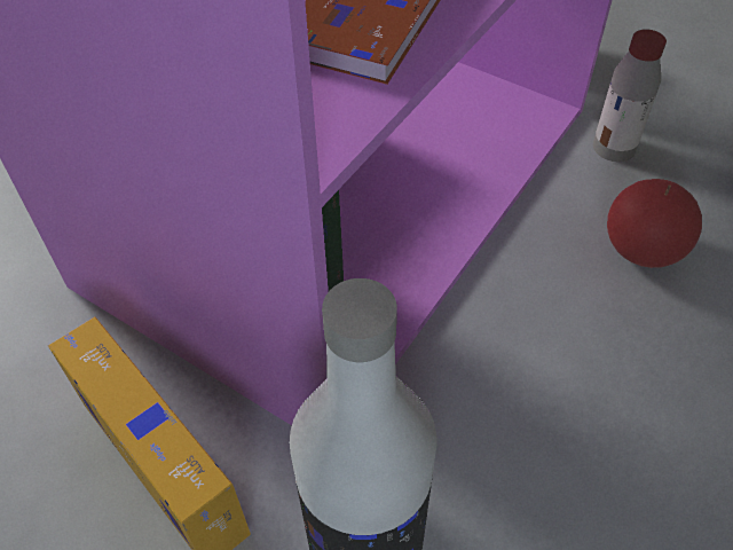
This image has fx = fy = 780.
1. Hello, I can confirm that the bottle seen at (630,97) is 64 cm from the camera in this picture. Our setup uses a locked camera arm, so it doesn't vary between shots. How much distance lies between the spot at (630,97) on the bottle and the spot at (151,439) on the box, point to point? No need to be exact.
46 cm
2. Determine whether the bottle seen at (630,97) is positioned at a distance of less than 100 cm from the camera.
Yes
